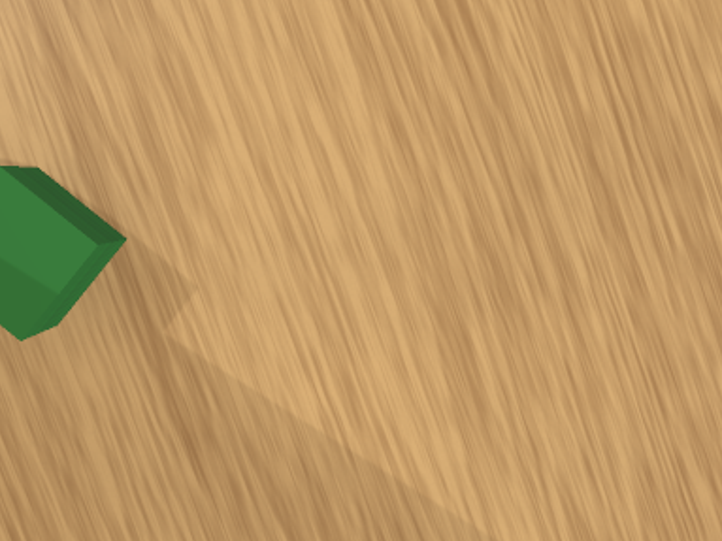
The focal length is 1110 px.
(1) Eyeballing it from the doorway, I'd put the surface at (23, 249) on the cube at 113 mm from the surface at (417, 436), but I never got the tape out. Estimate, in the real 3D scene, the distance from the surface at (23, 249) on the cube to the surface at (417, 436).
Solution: about 83 mm
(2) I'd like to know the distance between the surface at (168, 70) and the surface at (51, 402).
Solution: about 69 mm
